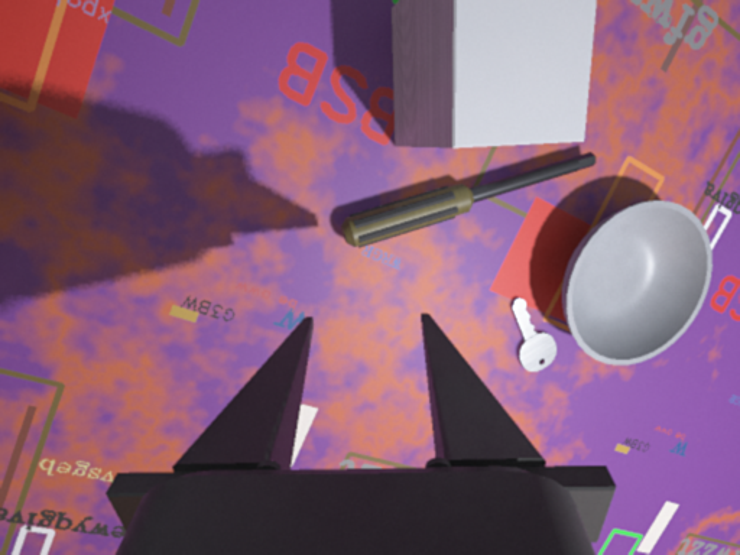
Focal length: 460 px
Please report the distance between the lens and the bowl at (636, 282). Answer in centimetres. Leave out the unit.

26.1

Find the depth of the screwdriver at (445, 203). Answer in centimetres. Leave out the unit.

20.9

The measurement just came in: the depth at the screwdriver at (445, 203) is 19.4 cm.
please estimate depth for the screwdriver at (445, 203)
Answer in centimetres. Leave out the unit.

19.4

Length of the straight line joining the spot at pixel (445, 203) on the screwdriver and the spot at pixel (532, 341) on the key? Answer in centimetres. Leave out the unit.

9.3

